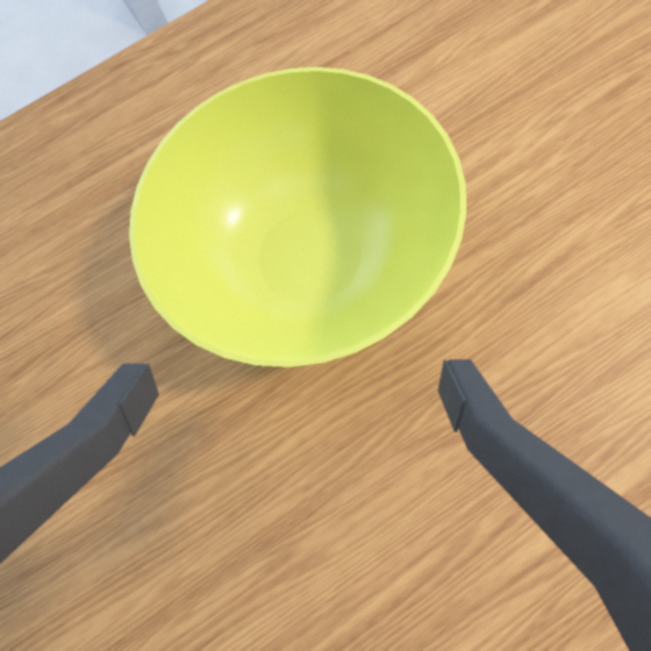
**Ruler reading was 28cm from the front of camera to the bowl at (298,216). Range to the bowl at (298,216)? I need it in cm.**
28cm

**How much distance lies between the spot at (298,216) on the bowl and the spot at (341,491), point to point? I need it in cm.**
roughly 19.9cm

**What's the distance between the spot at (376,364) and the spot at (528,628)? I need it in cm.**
roughly 16.7cm

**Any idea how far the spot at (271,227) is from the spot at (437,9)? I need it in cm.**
roughly 26.1cm

